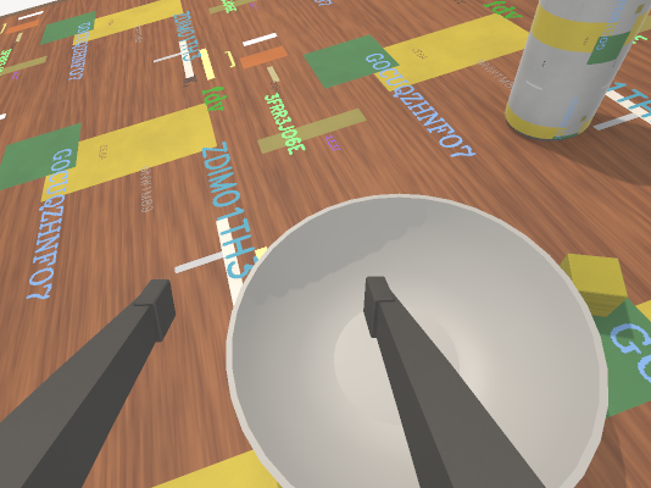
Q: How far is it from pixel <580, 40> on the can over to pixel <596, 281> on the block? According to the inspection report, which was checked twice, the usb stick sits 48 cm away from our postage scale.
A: From pixel <580, 40> on the can to pixel <596, 281> on the block it is 16.2 cm.
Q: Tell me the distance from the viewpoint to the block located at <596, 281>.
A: The distance between the lens and the block located at <596, 281> is 21.5 cm.
